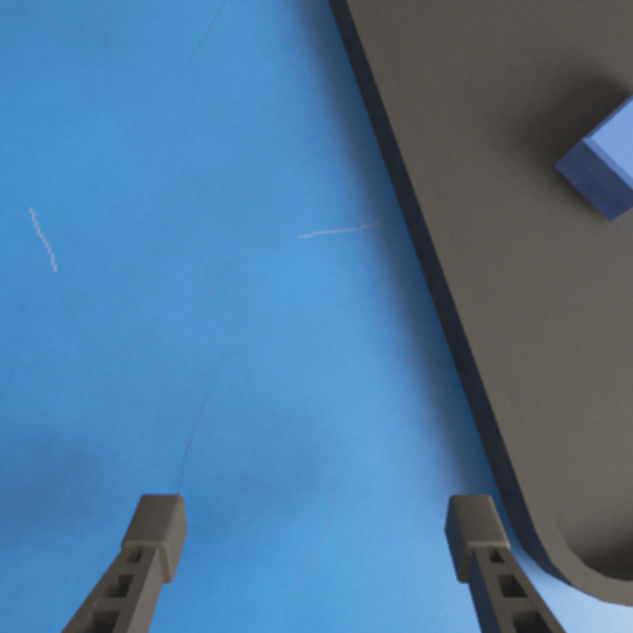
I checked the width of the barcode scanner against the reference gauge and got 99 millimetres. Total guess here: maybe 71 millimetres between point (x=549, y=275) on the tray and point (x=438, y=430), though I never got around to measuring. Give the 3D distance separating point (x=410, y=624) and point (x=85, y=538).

91 millimetres

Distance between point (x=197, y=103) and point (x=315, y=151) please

43 millimetres

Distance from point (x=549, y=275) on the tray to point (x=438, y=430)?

64 millimetres

